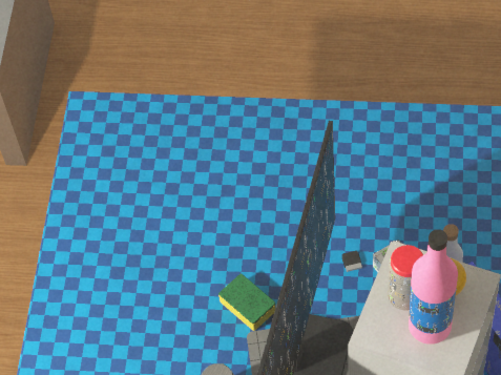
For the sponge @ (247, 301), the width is 0.08 m.
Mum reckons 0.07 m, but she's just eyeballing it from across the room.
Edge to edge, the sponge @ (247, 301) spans 0.08 m.
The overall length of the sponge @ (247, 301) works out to 0.11 m.
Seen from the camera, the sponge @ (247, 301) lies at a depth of 3.02 m.
